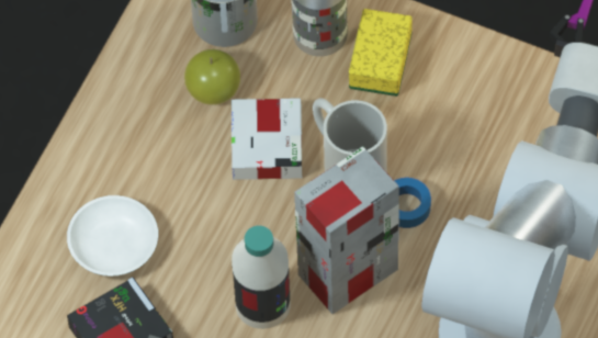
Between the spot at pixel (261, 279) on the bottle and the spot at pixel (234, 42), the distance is 0.4m.
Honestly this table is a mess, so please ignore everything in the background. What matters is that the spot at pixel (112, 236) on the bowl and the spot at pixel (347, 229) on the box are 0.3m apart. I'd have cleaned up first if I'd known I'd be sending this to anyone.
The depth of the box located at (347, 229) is 3.4m.
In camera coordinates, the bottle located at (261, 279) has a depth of 3.4m.
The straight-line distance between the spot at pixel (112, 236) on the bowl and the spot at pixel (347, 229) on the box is 0.3m.
